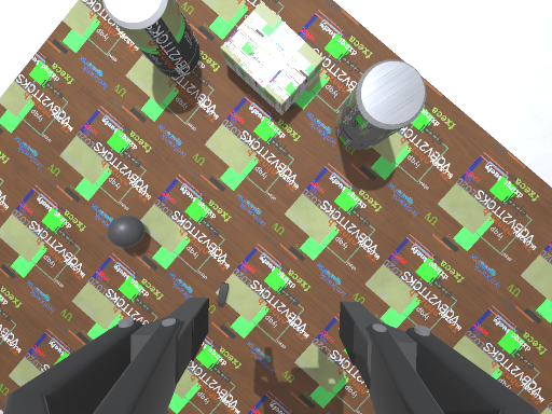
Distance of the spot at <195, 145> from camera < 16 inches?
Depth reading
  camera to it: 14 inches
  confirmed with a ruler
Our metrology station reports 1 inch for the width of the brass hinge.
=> yep
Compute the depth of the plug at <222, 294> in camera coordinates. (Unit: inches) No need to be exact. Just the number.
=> 14
